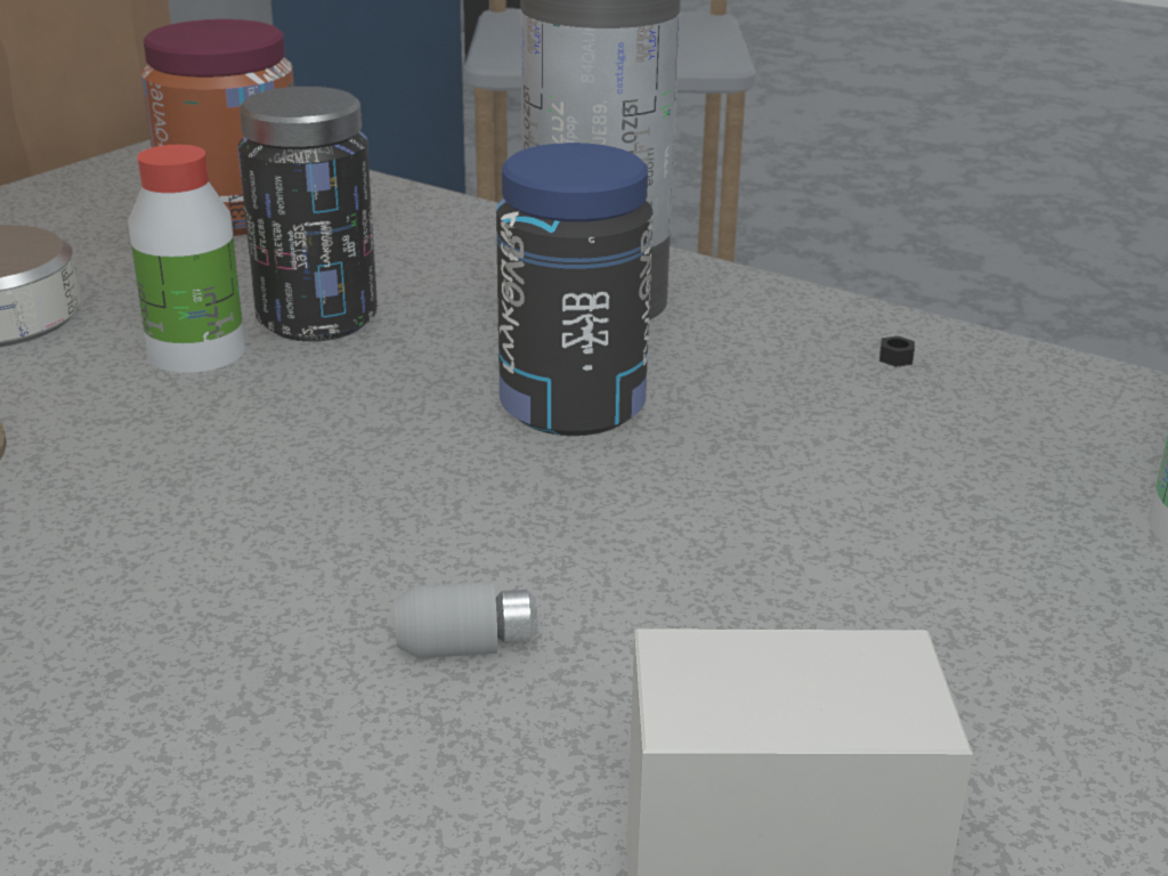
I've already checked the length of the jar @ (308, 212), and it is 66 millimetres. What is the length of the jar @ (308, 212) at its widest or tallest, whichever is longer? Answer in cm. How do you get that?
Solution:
Actual size = 6.6 cm (as stated)
Answer: 6.6 cm
